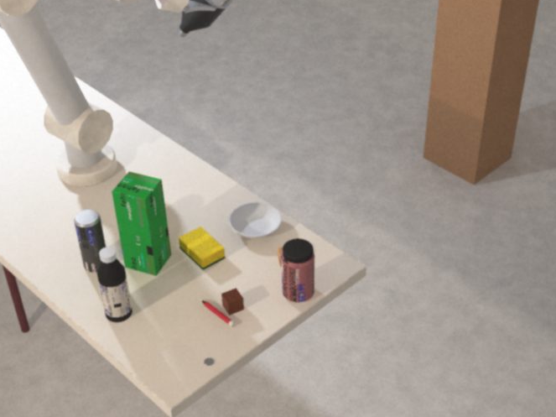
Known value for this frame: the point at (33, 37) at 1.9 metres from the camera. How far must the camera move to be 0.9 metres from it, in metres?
1 metre
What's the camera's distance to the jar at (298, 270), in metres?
1.82 metres
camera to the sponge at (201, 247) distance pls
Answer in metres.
1.97 metres
